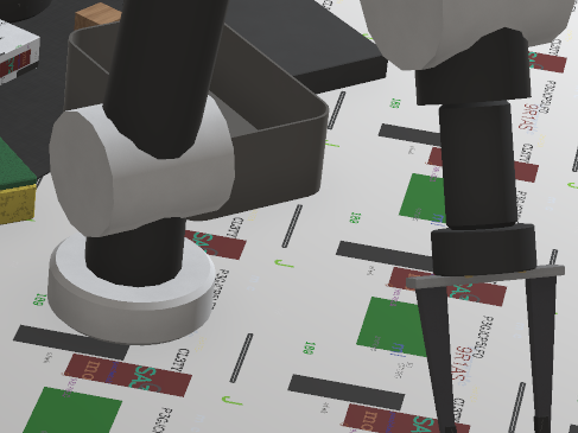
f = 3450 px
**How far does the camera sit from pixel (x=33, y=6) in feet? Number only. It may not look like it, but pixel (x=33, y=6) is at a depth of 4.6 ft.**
4.6

